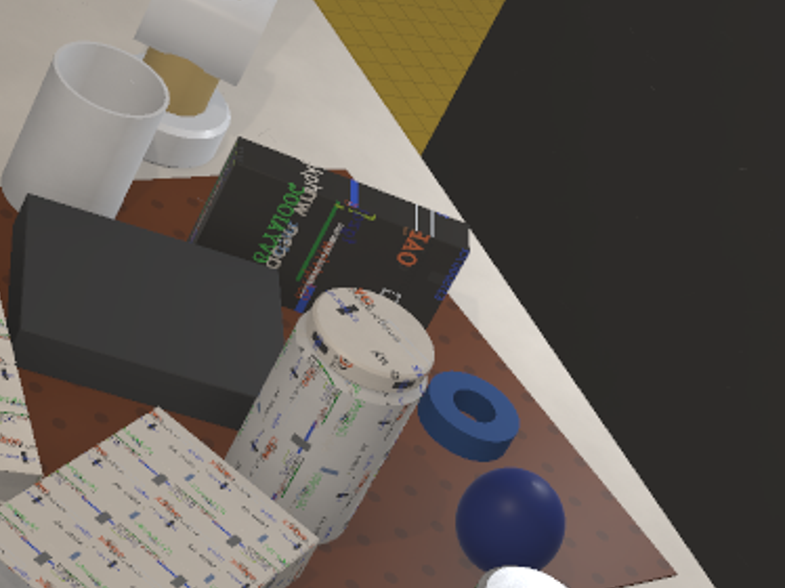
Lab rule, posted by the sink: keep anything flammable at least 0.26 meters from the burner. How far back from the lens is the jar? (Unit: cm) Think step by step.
Physical size: about 8.5 cm
Edge pixels: (270, 372), (394, 444)
Size in the image = sqrt((394 - 270)^2 + (444 - 372)^2) = 143 px
Focal length: about 2520 px
Depth = focal length * physical size / size in the image = 2520 * 8.5 / 143 = 149.8 cm
